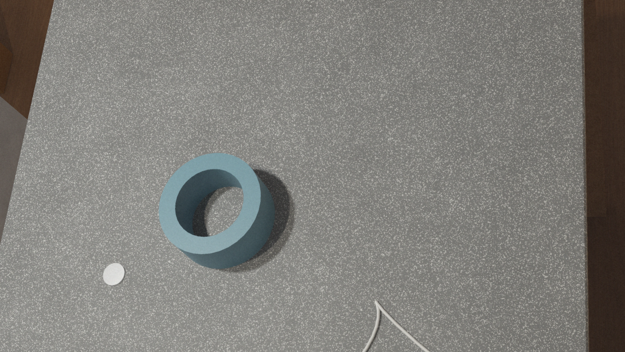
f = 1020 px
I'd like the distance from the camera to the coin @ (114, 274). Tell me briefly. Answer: The range from the camera to the coin @ (114, 274) is 1105 millimetres.
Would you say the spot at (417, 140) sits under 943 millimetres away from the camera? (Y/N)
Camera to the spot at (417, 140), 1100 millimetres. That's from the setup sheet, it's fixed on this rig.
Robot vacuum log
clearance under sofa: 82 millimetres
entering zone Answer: N
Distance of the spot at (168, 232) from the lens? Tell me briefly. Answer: Relative to the camera, the spot at (168, 232) sits at a depth of 1082 millimetres.
